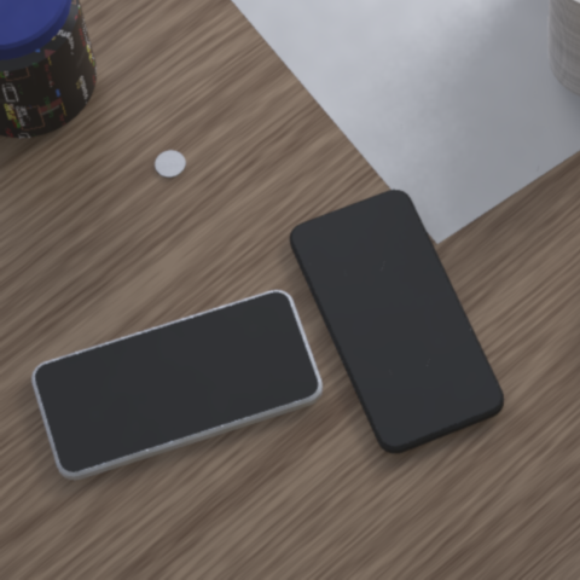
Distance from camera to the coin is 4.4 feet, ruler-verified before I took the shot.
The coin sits 4.4 feet from the camera.
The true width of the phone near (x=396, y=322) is 0.2 feet.
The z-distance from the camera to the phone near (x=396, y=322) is 4.2 feet.
